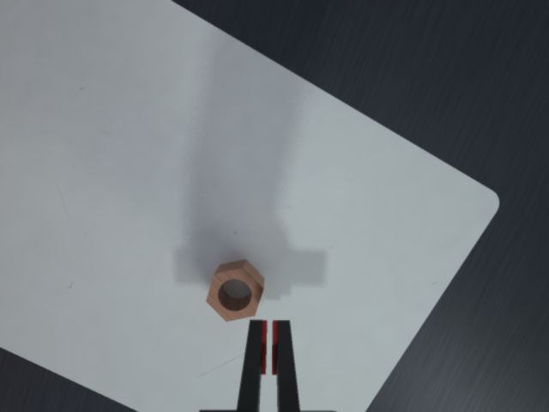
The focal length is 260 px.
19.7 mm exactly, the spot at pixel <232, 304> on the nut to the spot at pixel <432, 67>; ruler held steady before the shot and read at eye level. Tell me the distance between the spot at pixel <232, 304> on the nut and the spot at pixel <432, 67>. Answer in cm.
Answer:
I think there's been a mix-up: it looks like 19.7 centimeters, not 19.7 mm.
